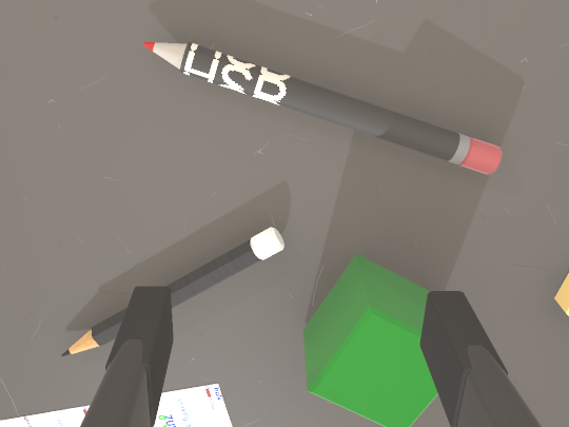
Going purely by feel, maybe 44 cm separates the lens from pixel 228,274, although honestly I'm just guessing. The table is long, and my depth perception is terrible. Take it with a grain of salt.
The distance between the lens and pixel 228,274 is 21 cm.
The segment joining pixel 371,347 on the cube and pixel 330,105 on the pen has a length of 8 cm.
